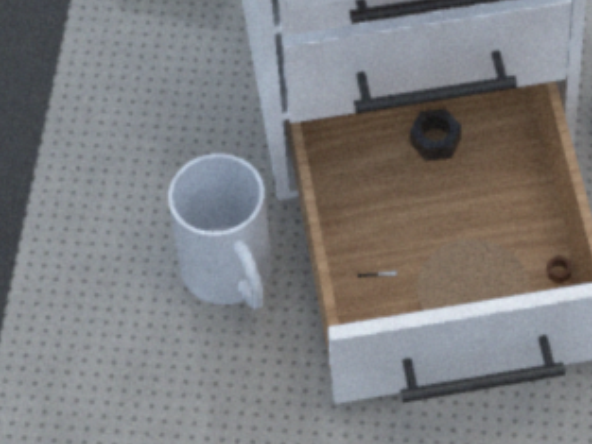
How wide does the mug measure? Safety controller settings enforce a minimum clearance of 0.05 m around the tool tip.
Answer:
0.07 m
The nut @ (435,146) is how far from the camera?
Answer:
2.06 m
